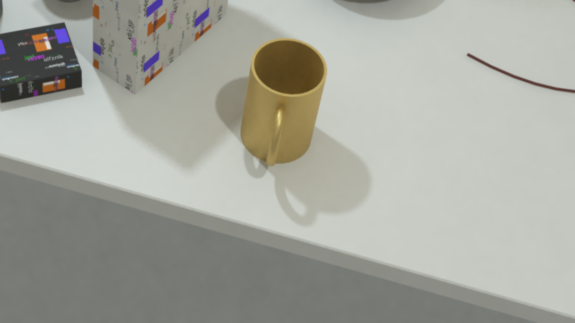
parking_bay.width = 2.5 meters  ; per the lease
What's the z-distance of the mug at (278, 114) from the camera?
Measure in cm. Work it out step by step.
Physical size: about 13.2 cm
Edge pixels: (266, 162), (295, 39)
Size in the image = sqrt((295 - 266)^2 + (162 - 39)^2) = 126 px
Focal length: about 1220 px
Depth = focal length * physical size / size in the image = 1220 * 13.2 / 126 = 127.8 cm
